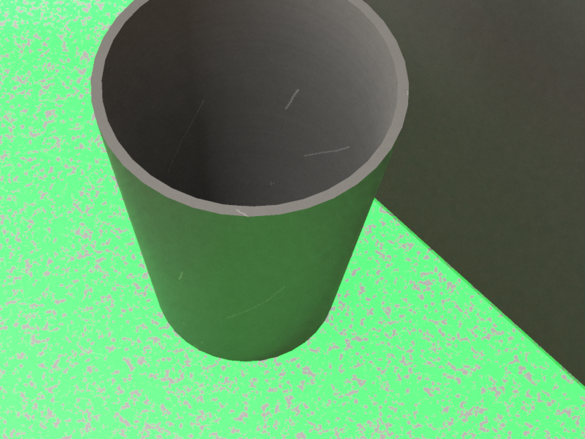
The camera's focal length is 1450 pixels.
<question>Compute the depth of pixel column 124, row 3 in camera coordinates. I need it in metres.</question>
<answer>0.551 m</answer>
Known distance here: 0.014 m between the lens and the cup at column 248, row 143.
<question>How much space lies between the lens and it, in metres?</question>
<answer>I think there's been a mix-up: it looks like 0.475 m, not 0.014 m.</answer>
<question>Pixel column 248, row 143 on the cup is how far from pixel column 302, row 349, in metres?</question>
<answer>0.07 m</answer>
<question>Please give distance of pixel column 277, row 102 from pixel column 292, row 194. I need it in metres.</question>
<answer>0.042 m</answer>
